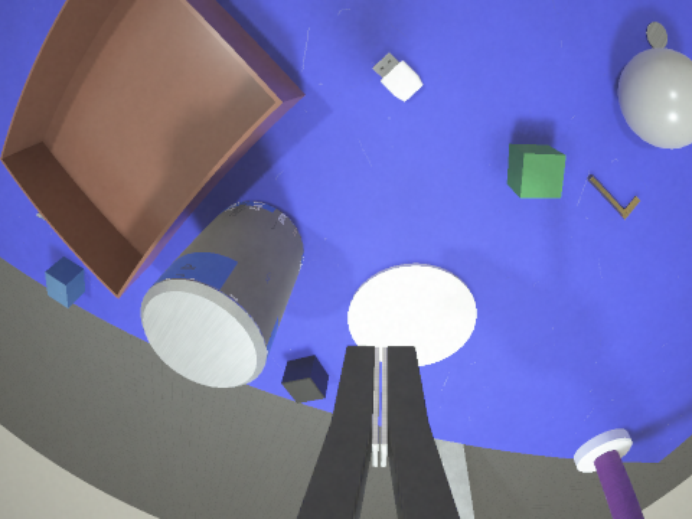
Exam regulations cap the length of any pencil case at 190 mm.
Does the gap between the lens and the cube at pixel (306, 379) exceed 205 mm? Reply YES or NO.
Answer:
YES
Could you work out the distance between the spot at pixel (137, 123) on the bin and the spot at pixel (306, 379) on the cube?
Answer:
244 mm
